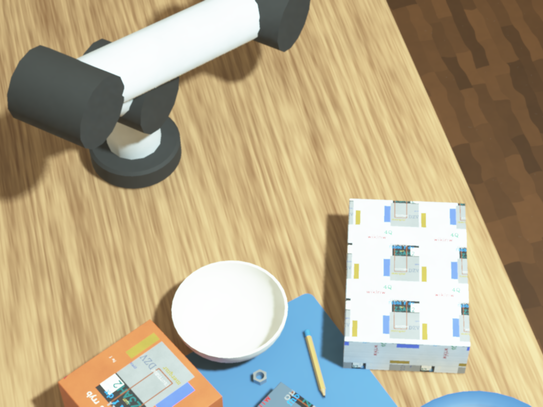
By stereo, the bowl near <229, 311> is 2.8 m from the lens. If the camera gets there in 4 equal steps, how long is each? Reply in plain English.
That would be 0.7 m.

